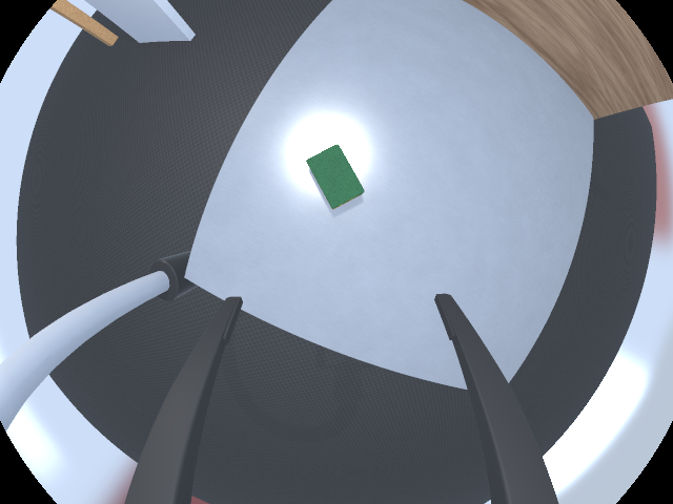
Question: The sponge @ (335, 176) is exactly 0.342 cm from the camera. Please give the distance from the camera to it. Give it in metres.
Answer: I think there's been a mix-up: it looks like 0.342 m, not 0.342 cm.

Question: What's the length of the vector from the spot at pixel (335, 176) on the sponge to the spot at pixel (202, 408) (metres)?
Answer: 0.33 m.

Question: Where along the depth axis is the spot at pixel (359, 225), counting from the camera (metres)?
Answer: 0.392 m.

